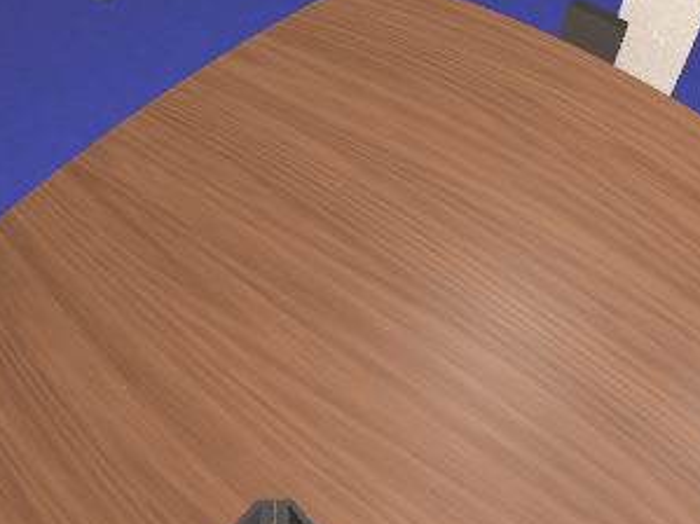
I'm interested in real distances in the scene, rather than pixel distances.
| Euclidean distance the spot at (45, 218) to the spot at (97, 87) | 161.8 cm |
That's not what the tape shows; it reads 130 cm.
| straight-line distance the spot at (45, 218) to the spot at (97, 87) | 130 cm |
